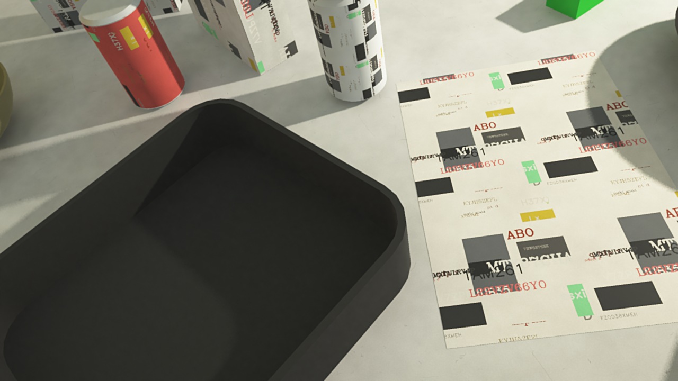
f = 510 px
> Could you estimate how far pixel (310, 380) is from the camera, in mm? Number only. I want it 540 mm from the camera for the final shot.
353
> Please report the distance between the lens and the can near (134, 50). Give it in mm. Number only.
533
